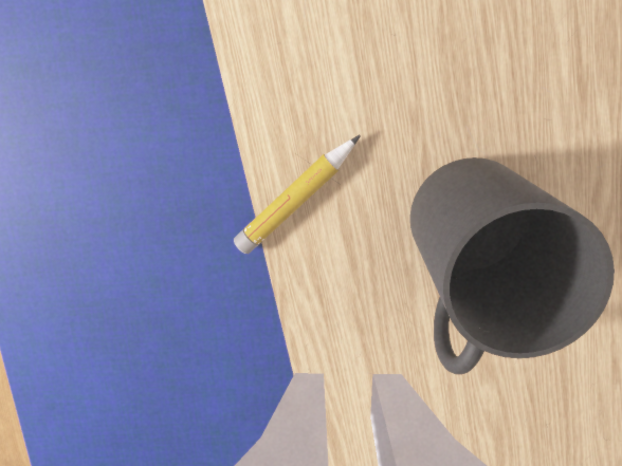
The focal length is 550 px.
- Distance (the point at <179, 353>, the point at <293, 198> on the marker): 15 cm
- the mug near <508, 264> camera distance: 36 cm
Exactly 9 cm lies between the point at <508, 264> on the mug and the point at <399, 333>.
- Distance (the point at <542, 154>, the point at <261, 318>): 22 cm
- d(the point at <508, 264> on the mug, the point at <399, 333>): 9 cm
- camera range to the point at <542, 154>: 35 cm
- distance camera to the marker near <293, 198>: 35 cm
